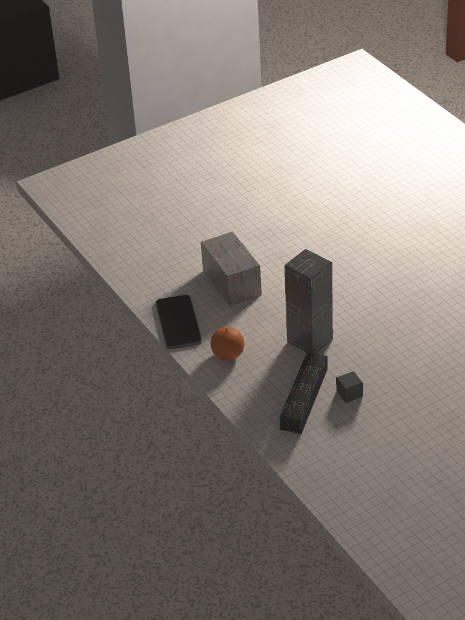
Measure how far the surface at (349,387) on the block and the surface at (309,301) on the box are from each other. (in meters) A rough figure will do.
0.2 m
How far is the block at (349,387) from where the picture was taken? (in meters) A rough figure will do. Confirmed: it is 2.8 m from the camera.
2.8 m
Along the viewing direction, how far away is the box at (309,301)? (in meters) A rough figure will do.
2.8 m
